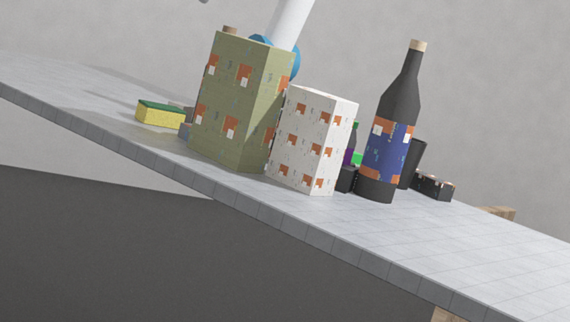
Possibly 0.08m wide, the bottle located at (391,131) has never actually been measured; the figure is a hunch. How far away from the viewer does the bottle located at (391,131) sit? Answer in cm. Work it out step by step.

Actual size ≈ 7.5 cm
Endpoints: (375, 114), (415, 126)
Size in pixels = √((415 - 375)² + (126 - 114)²) = 42 px
Focal length ≈ 780 px
Depth = focal length · actual size / size in pixels = 780 · 7.5 / 42 = 139.3 cm
